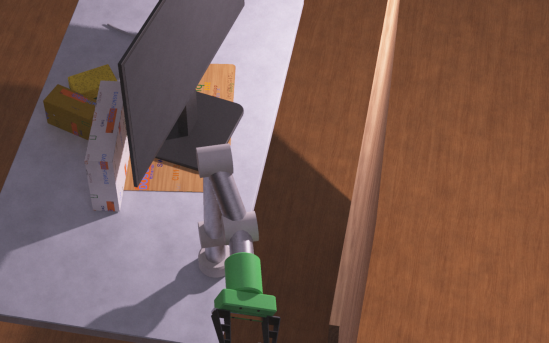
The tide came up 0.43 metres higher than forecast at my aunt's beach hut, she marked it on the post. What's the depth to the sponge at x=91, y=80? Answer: 3.01 metres
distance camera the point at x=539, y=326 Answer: 3.7 metres
